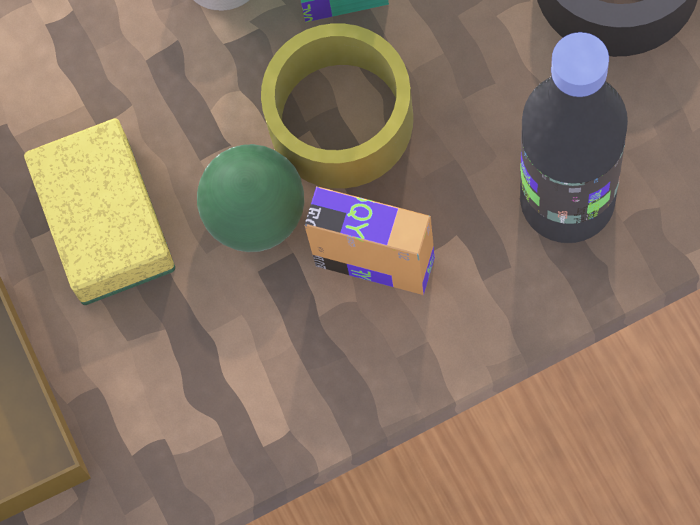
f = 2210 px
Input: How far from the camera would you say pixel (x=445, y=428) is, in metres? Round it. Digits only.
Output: 2.3
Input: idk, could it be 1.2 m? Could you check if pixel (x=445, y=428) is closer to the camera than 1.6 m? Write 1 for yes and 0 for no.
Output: 0
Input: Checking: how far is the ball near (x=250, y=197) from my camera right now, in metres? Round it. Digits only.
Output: 1.3
